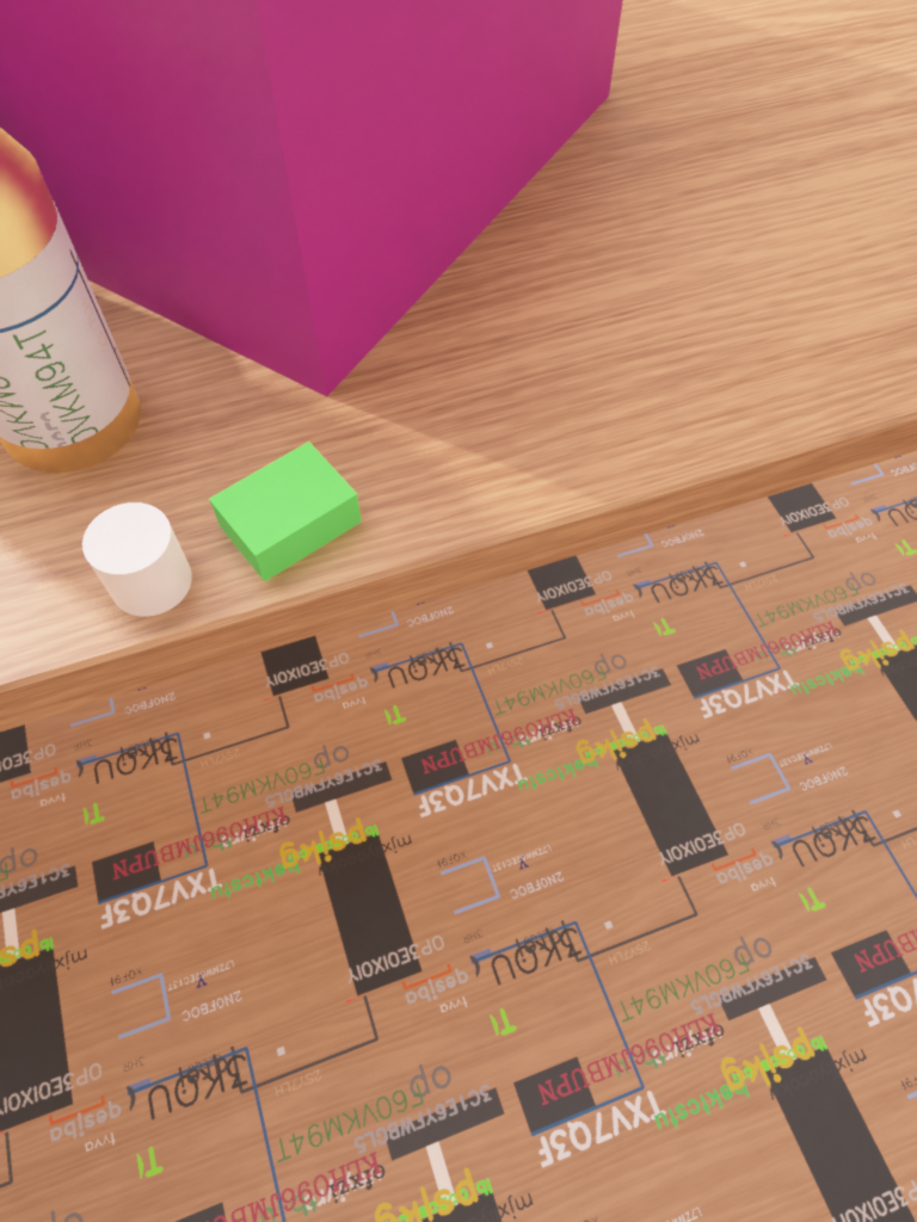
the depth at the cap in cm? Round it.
30
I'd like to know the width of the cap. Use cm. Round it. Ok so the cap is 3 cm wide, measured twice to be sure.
3
